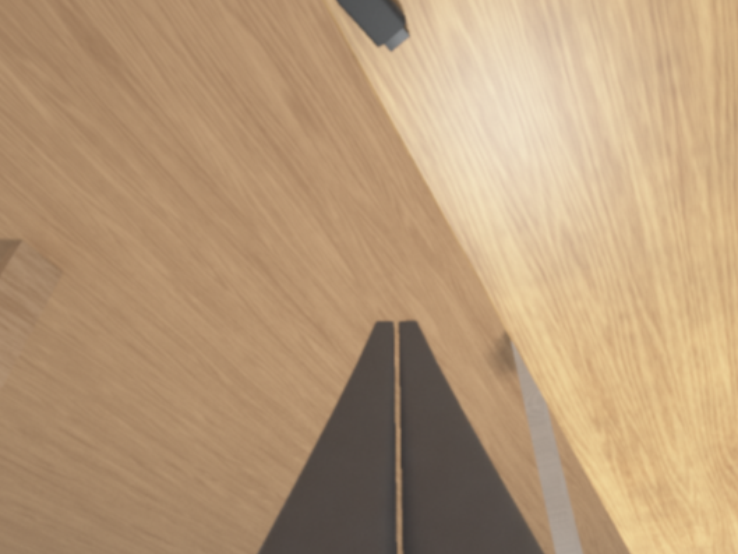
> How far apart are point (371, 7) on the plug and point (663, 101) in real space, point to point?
I'd say 0.18 m.
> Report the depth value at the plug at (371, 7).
Looks like 0.29 m.
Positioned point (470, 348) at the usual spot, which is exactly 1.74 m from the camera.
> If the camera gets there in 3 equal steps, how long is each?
That comes to 0.58 m.
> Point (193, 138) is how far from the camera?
The camera is 1.25 m from point (193, 138).
